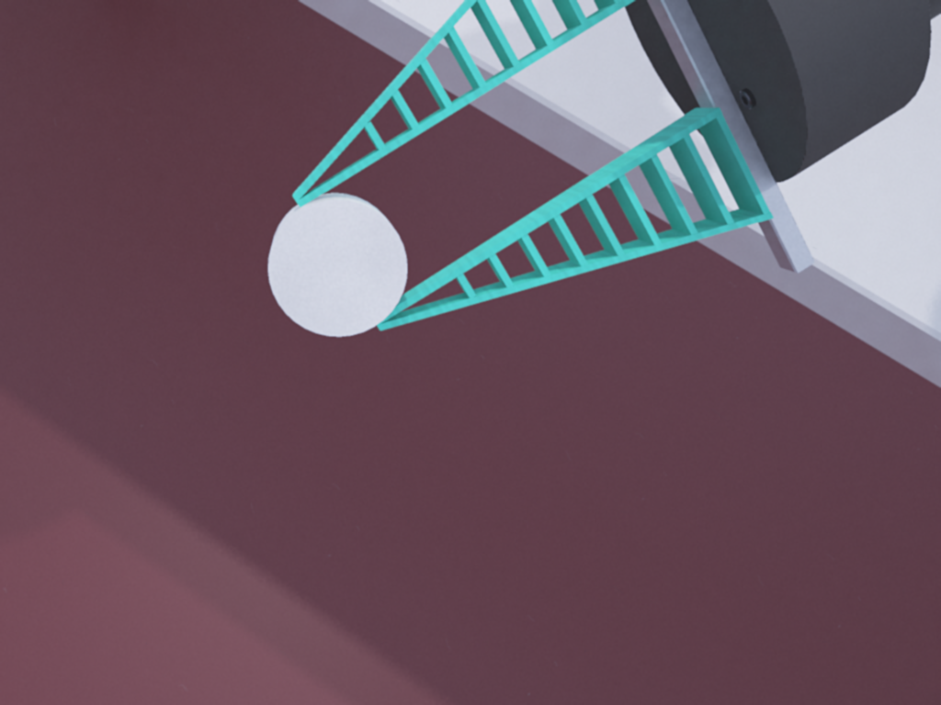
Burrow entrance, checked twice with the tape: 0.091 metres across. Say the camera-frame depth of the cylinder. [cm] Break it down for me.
Physical size ≈ 3.3 cm
Edge pixels: (285, 215), (386, 316)
Size in the image = sqrt((386 - 285)^2 + (316 - 215)^2) = 143 px
Focal length ≈ 970 px
Depth = focal length * physical size / size in the image = 970 * 3.3 / 143 = 22.4 cm
